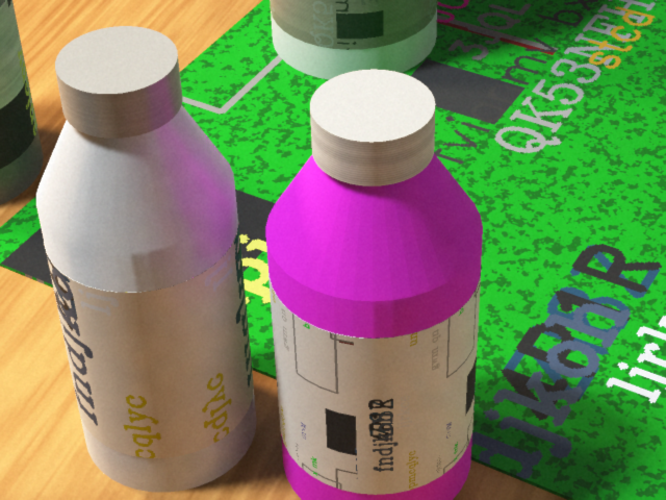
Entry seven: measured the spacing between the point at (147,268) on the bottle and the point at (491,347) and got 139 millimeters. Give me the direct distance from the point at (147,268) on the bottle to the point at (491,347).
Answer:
139 millimeters
